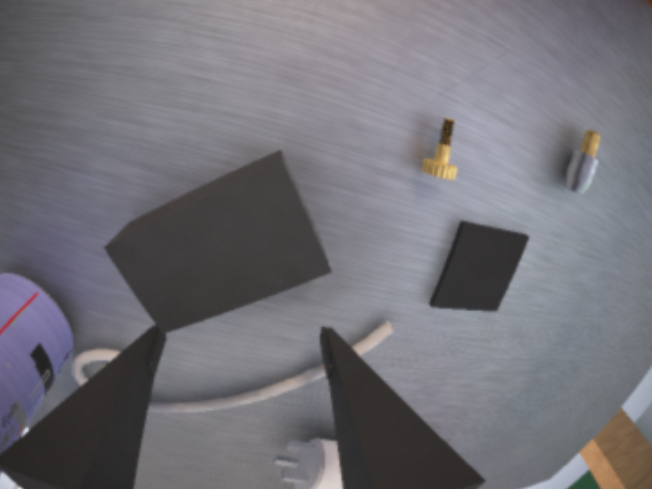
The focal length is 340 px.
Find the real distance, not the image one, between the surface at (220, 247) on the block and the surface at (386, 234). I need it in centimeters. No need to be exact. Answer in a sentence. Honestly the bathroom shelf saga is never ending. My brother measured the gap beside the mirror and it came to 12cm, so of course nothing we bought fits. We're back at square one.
The straight-line distance between the surface at (220, 247) on the block and the surface at (386, 234) is 7cm.
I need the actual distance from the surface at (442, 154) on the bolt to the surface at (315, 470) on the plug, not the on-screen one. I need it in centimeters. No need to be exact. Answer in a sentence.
As the crow flies, the surface at (442, 154) on the bolt to the surface at (315, 470) on the plug is 19cm.
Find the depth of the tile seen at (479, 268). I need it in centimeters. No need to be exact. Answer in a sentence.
The tile seen at (479, 268) has a depth from the camera of 16cm.
